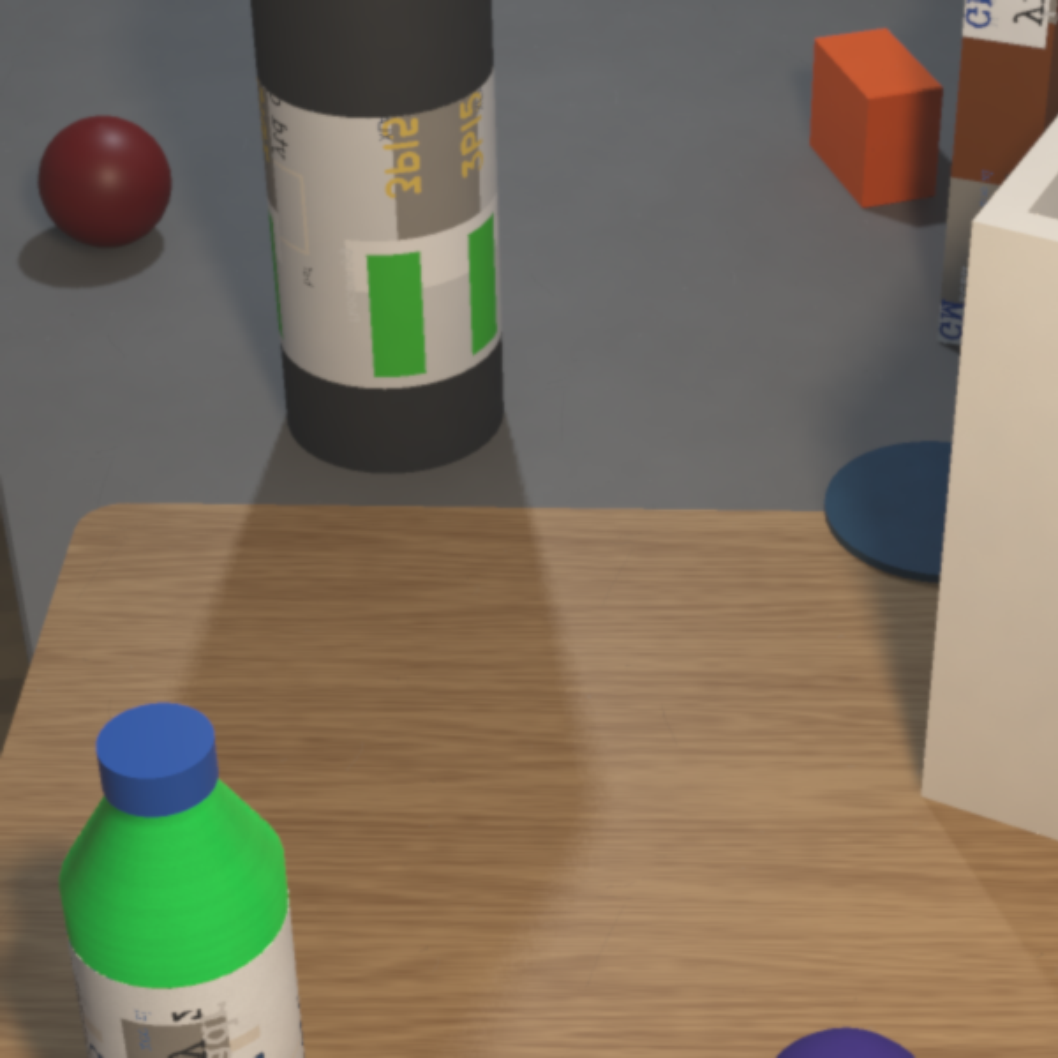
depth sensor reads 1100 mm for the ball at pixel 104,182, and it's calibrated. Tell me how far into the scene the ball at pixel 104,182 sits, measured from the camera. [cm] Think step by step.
Depth ≈ 110.0 cm, as given
There's nothing to calculate: the depth is 110.0 cm.
